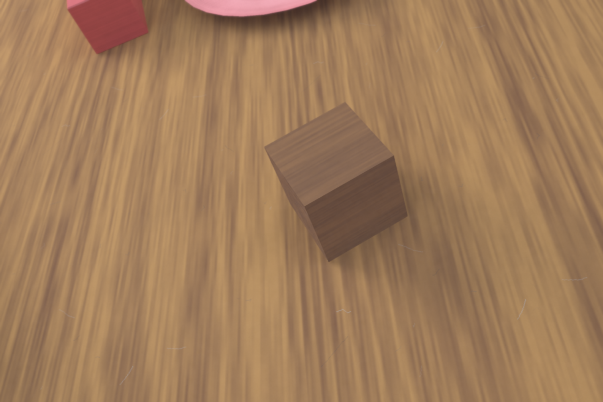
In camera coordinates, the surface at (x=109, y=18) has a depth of 47cm.
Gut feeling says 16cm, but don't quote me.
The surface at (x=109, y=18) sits 47cm from the camera.
